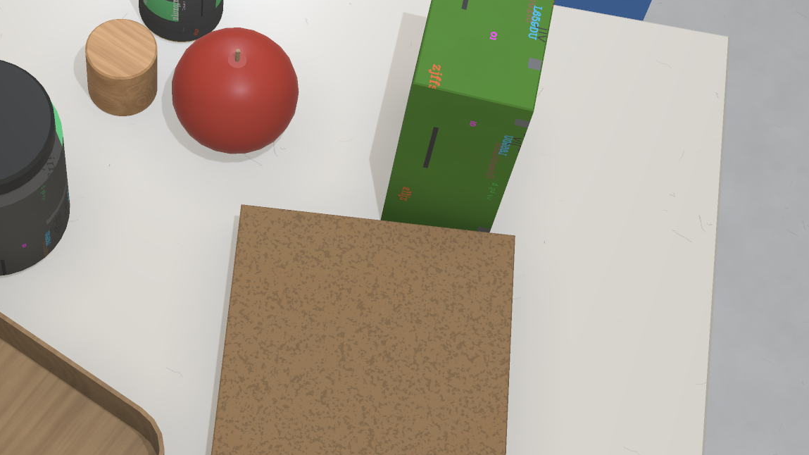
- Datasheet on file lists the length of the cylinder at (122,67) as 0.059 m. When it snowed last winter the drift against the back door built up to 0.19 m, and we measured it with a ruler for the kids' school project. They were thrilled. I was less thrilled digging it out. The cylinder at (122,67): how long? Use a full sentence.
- The longest visible dimension of the cylinder at (122,67) is 0.059 m.
